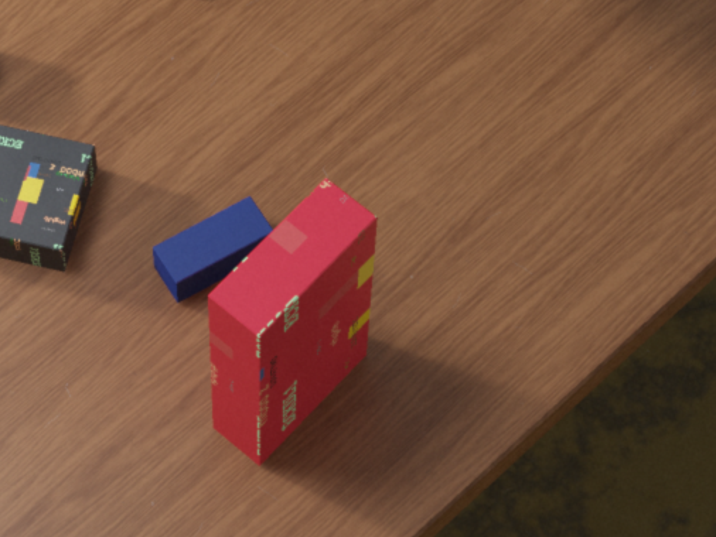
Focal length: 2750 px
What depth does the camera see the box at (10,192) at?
1.61m
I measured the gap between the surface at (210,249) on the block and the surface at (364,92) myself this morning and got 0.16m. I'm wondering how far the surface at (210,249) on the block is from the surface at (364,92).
0.16m
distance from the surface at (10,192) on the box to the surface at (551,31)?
0.36m
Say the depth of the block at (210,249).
1.65m
